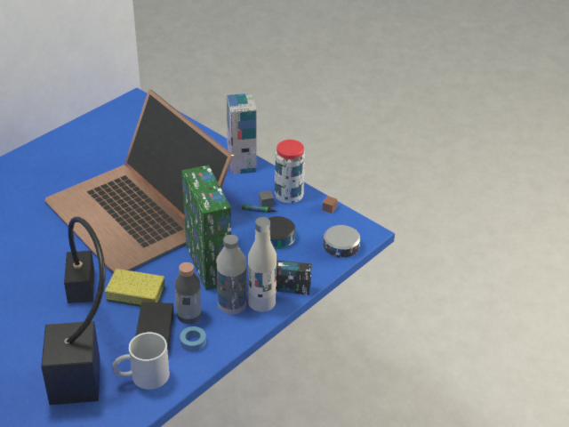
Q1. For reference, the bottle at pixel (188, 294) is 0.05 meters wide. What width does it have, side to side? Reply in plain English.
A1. The physical width of the bottle at pixel (188, 294) comes out to 0.05 meters.

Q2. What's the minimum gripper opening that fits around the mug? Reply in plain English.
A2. In reality, the mug is 0.09 meters wide.

